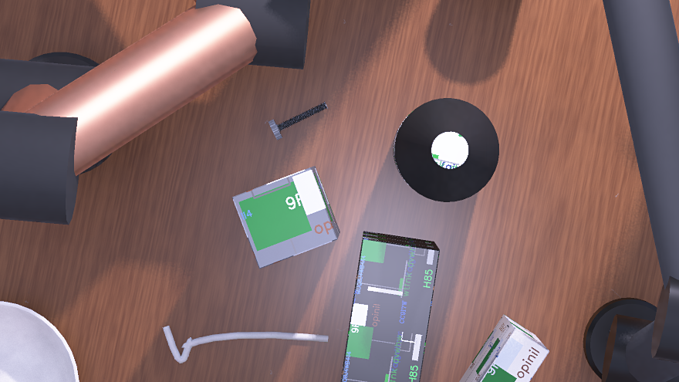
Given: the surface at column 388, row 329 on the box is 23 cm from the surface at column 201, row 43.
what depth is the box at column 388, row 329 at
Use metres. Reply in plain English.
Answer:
The camera is 1.76 metres from the box at column 388, row 329.
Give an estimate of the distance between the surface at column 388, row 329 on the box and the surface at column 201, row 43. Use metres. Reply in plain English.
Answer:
From what you told me, 0.23 metres.
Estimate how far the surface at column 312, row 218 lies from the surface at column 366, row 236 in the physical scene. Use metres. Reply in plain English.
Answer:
It comes to 0.06 metres.
